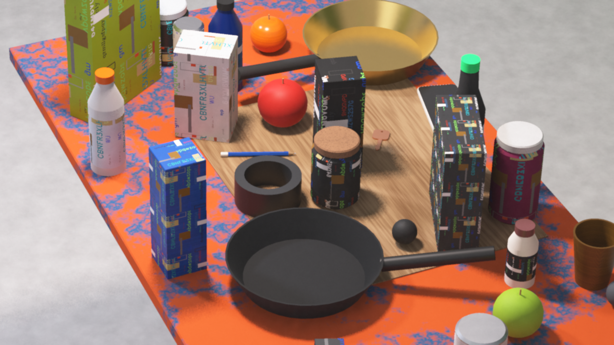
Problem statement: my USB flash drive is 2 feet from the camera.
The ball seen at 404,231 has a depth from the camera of 10.3 feet.
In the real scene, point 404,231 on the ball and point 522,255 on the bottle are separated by 0.6 feet, point to point.
